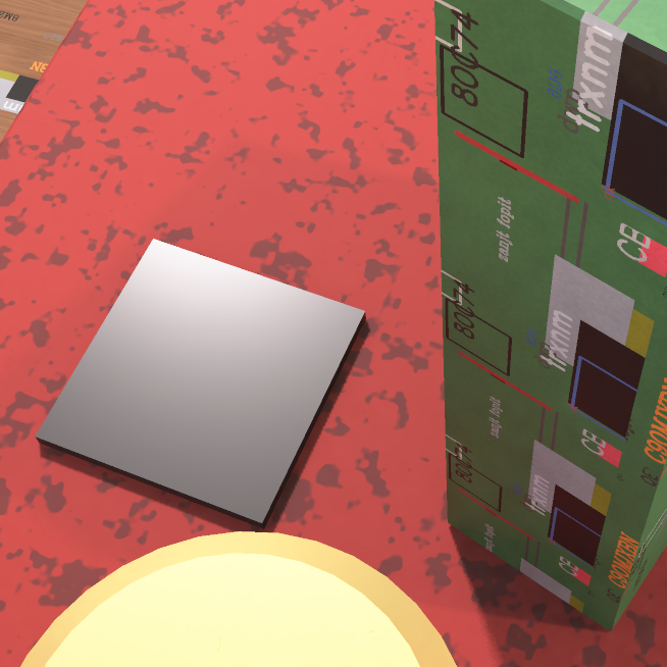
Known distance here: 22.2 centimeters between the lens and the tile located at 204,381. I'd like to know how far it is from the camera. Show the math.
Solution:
Depth: about 22.2 cm (as stated)
There's nothing to calculate: the depth is 22.2 cm.
